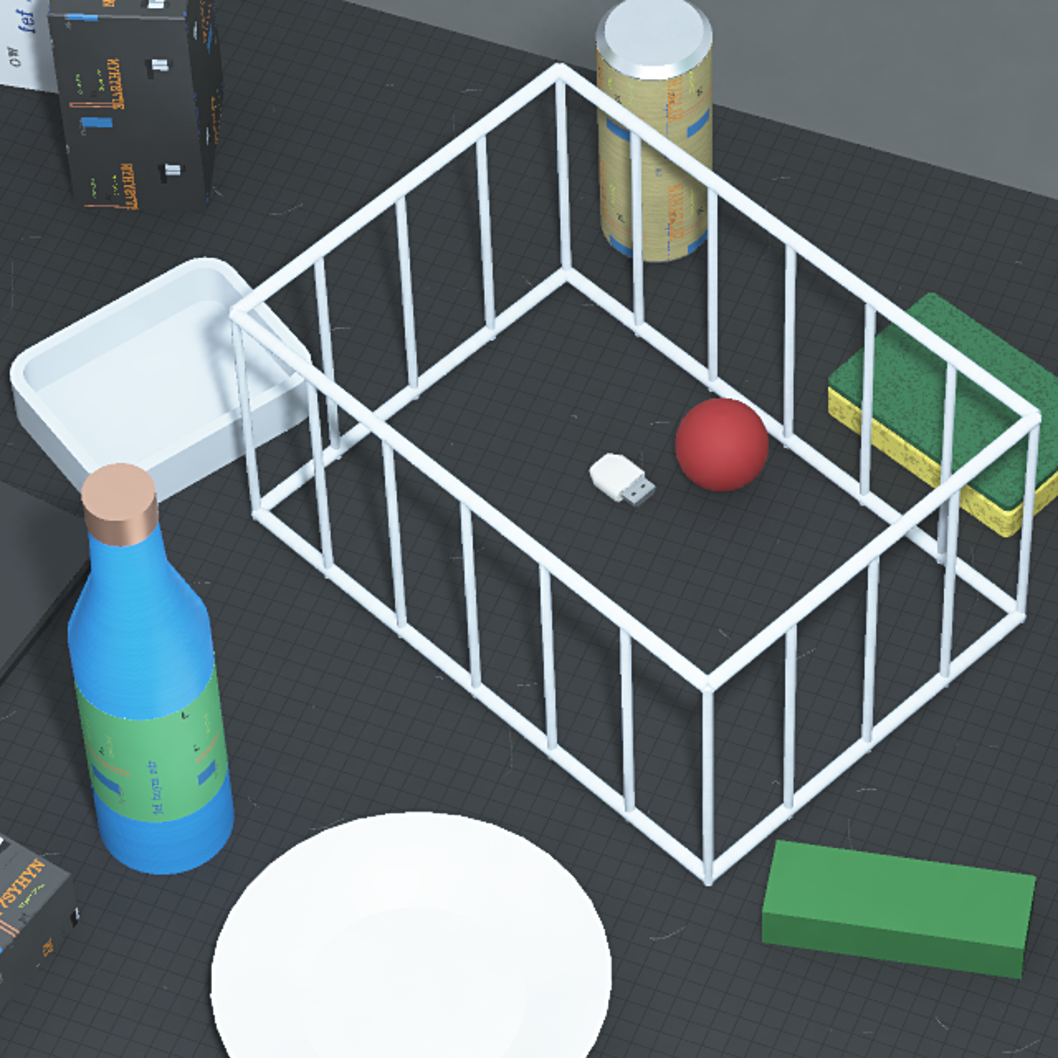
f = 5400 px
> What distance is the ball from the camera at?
2.43 metres
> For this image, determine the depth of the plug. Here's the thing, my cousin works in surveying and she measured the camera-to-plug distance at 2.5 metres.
2.5 metres
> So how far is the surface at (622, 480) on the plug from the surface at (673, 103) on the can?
0.18 metres
